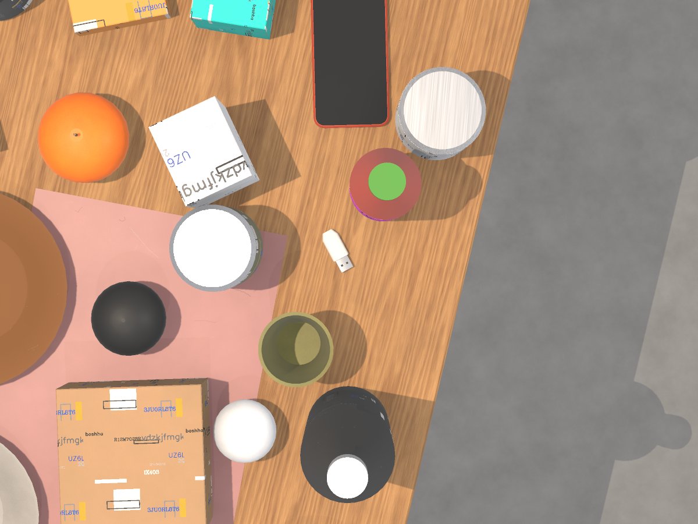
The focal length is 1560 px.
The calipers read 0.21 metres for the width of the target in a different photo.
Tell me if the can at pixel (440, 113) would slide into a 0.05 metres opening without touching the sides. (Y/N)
N
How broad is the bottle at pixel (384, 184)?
0.06 metres
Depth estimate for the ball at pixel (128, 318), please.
1.37 metres
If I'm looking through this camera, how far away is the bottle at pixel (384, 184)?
1.24 metres
